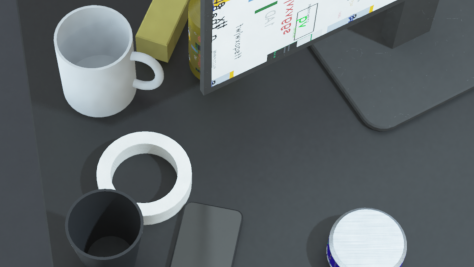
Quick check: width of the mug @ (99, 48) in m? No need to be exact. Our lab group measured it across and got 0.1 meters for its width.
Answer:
0.1 meters
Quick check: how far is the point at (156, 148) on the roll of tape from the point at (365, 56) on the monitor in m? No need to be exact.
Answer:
0.3 meters
